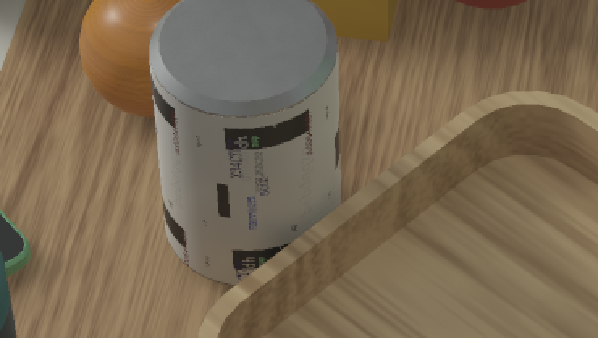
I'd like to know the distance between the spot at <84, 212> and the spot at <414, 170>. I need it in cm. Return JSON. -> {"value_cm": 14.3}
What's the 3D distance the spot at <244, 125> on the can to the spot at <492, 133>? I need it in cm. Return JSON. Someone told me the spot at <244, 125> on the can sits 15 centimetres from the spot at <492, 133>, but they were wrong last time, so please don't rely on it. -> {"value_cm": 14.5}
